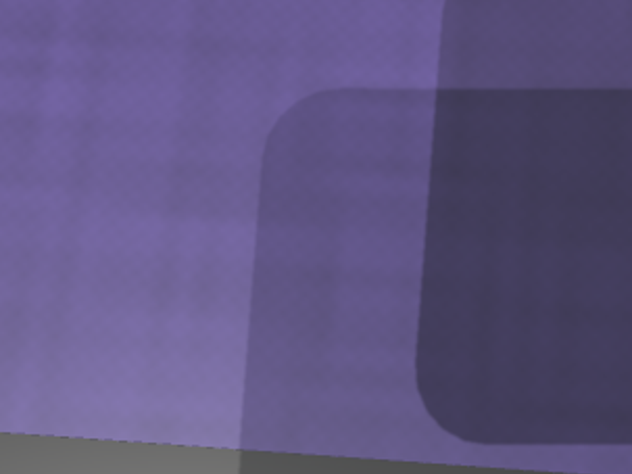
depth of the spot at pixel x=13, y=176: 0.104 metres
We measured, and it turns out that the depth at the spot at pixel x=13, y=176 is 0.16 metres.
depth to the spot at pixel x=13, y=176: 0.16 metres
